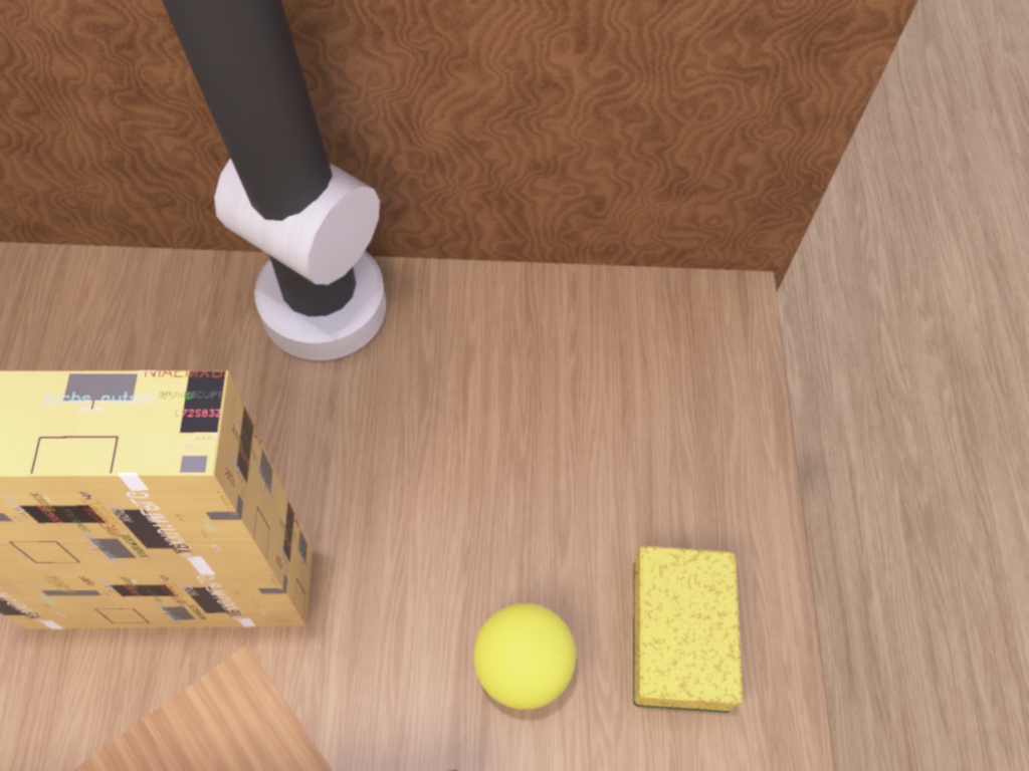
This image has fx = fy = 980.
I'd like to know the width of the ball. 64 millimeters
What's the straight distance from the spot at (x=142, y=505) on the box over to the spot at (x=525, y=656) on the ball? 254 millimeters
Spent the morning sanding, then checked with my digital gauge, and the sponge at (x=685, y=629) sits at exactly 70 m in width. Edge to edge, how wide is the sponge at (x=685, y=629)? It looks closer to 70 millimeters, so I'd double-check that 70 m.
